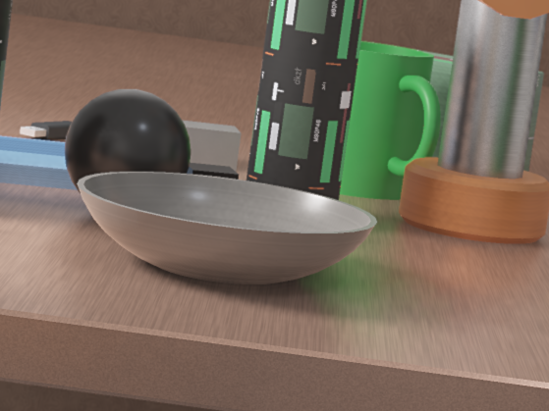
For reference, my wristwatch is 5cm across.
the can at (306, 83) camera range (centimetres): 112
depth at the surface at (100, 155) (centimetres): 106
